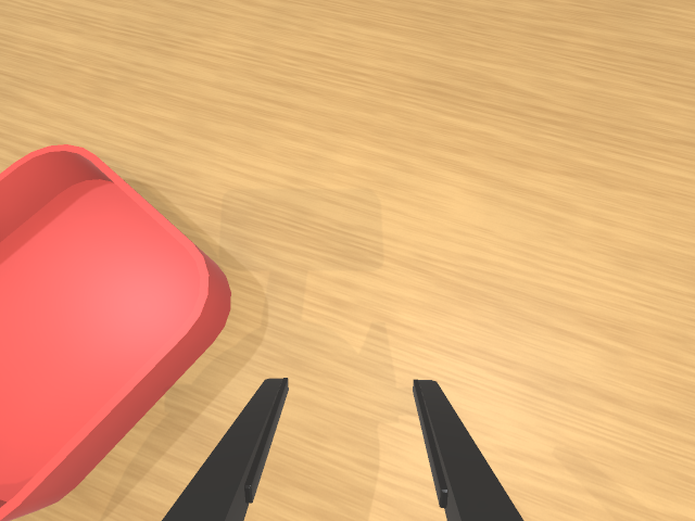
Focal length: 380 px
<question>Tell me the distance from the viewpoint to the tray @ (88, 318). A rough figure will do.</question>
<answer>20 cm</answer>
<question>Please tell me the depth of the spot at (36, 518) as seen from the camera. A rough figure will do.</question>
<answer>17 cm</answer>
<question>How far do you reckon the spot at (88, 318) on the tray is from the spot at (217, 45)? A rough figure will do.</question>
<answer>20 cm</answer>
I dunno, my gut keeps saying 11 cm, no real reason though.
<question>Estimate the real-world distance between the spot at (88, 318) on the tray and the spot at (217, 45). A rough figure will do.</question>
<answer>20 cm</answer>
